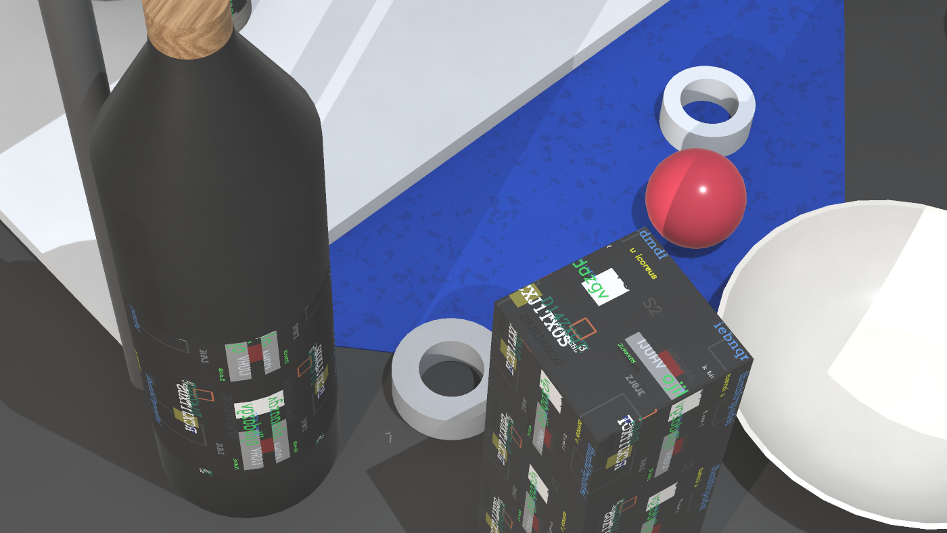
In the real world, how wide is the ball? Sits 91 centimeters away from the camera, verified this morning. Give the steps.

Distance from the camera ≈ 91.0 cm (given)
Endpoints: (645, 198), (746, 198)
Size in pixels = 746 − 645 = 101 px
Focal length ≈ 1790 px
Real size = distance from the camera × size in pixels ÷ focal length = 91.0 × 101 ÷ 1790 = 5.1 cm
